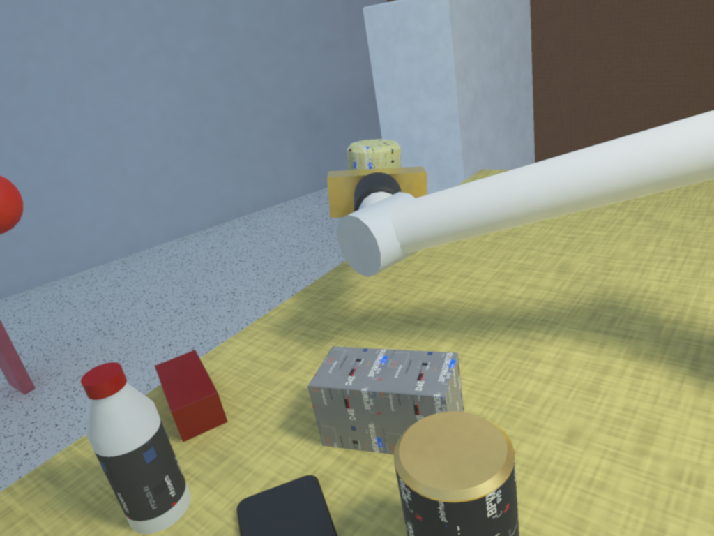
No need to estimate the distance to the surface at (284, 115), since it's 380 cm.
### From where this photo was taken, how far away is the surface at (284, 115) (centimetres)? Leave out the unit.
380

